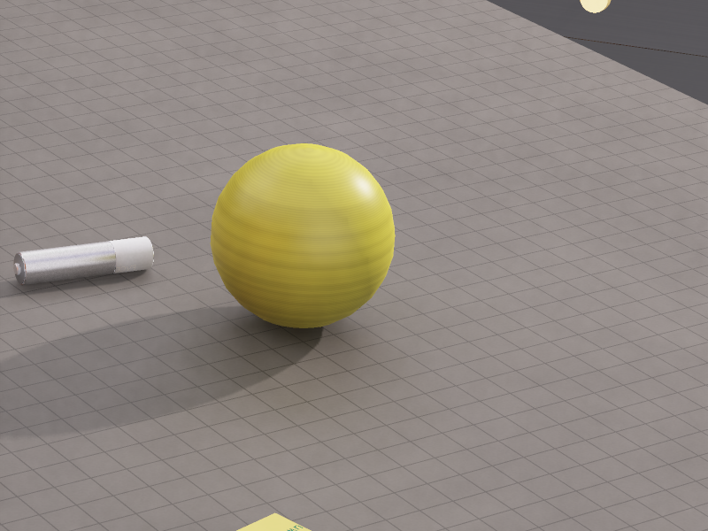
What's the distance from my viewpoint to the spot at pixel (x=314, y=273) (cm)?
About 87.4 centimetres

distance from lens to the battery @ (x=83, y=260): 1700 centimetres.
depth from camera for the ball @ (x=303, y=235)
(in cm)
About 87.1 centimetres

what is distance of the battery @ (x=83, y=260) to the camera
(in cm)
It looks closer to 92.1 centimetres, so I'd double-check that 1700 centimetres.

